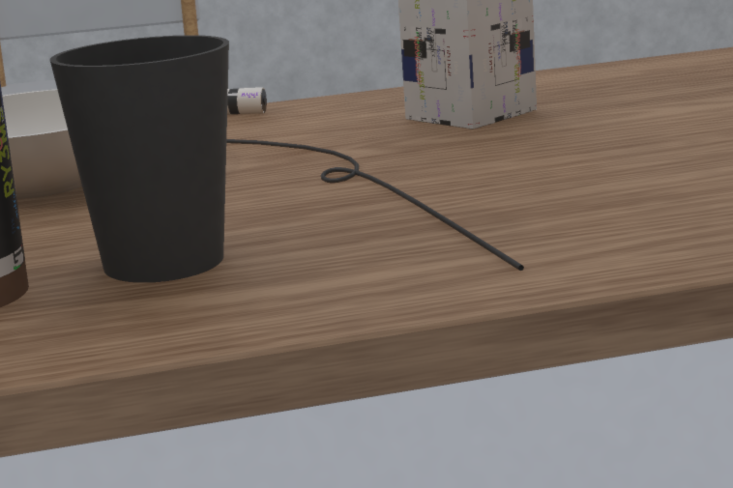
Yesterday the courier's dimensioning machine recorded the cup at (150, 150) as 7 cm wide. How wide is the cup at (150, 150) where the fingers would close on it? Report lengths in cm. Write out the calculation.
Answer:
True span = 7.0 cm (from the question)
No estimate is needed, so the answer is 7.0 cm.
